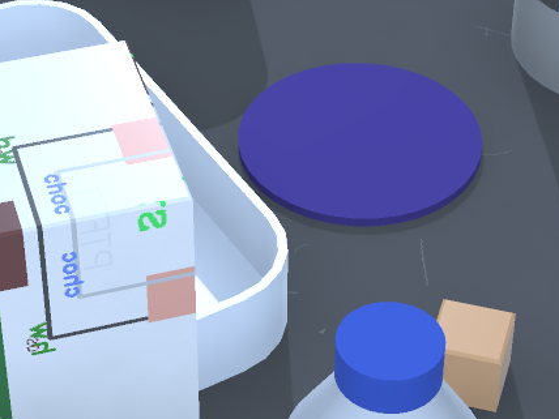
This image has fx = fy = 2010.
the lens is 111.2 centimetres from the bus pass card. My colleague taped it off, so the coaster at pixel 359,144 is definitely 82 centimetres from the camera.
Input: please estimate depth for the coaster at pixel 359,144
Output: 82 centimetres
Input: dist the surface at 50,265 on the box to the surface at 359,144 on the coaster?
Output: 31.8 centimetres
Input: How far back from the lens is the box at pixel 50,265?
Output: 51.8 centimetres
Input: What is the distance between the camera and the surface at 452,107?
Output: 83.8 centimetres
